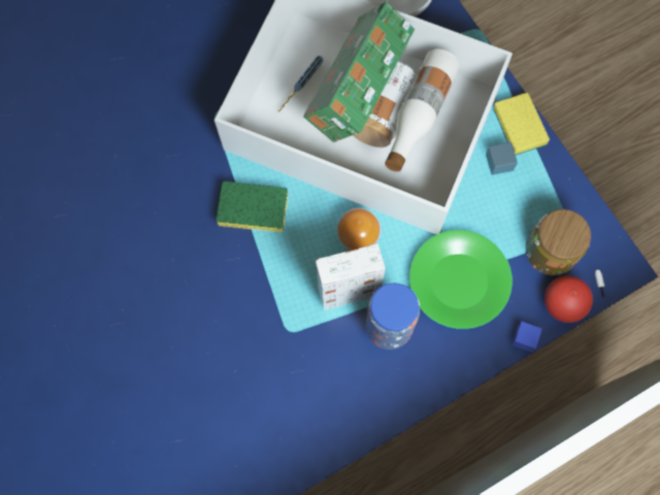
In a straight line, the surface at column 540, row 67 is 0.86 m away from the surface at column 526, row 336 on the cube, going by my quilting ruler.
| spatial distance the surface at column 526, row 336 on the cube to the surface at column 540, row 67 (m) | 0.86 |
